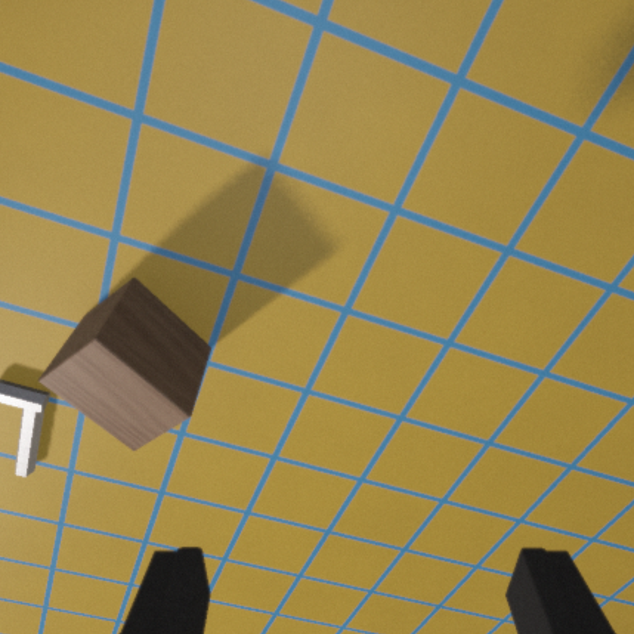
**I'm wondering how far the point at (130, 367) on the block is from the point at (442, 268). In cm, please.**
approximately 9.9 cm

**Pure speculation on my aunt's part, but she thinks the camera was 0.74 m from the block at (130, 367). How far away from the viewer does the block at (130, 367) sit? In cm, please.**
approximately 14 cm

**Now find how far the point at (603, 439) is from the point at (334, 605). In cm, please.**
approximately 16.4 cm

